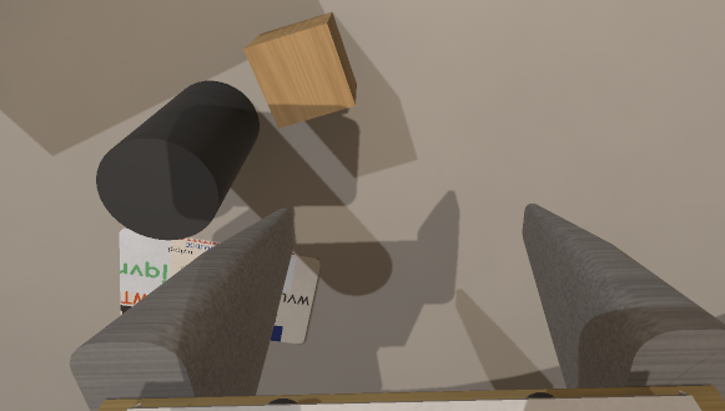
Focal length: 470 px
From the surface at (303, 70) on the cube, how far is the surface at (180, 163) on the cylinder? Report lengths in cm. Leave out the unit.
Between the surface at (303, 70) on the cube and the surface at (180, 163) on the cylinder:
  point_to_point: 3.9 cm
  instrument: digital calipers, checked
3.9

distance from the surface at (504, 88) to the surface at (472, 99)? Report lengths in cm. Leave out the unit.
1.1

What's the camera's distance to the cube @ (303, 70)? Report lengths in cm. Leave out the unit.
12.6

